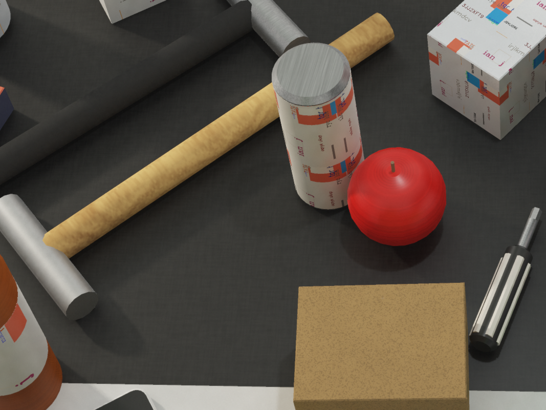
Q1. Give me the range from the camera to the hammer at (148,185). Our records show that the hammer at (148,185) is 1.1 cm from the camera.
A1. I think there's been a mix-up: it looks like 1.143 metres, not 1.1 cm.

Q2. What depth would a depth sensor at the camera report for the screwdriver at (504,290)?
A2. It's 1.057 metres away.

